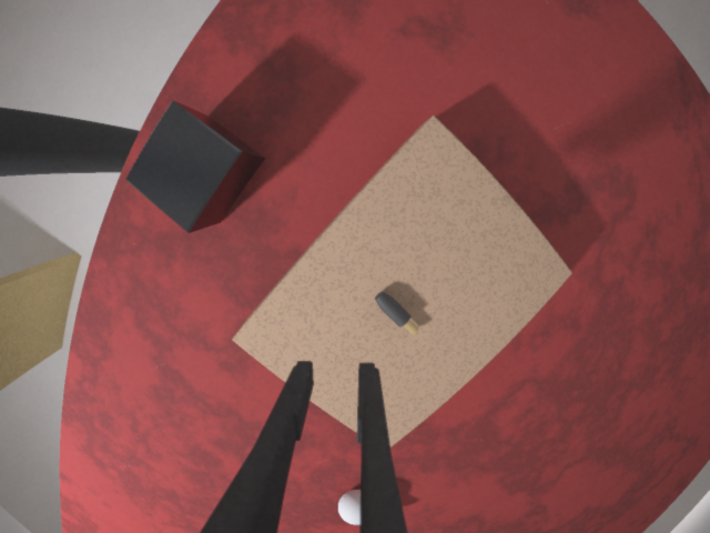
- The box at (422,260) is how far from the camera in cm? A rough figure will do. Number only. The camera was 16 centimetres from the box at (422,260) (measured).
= 16
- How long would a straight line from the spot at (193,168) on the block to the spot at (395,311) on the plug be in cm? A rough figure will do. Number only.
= 11
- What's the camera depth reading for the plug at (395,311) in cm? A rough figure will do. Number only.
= 16
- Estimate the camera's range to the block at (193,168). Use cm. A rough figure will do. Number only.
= 14
